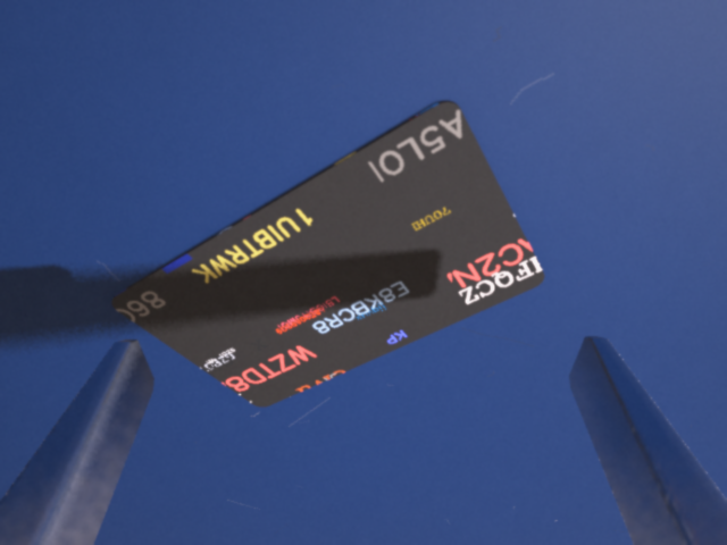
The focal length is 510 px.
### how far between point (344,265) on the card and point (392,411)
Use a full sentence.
Measured point to point, point (344,265) on the card and point (392,411) are 6.2 centimetres apart.

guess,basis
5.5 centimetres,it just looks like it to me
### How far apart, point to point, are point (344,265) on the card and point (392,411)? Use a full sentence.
In the real scene, point (344,265) on the card and point (392,411) are separated by 6.2 centimetres, point to point.

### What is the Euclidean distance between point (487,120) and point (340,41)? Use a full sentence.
The vector from point (487,120) to point (340,41) has a length of 3 centimetres.

